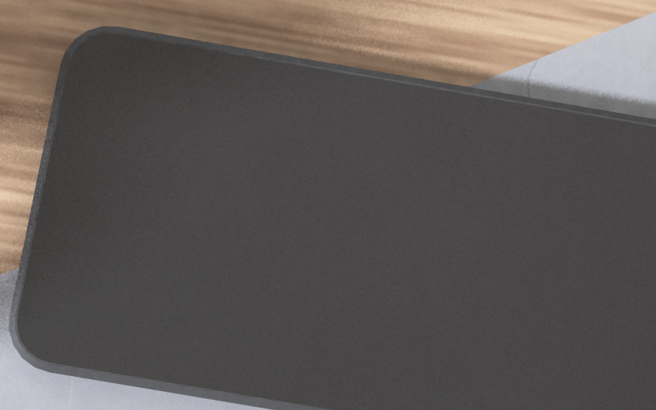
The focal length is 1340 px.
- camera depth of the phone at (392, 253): 271 mm
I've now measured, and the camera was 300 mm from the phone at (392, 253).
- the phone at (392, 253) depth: 300 mm
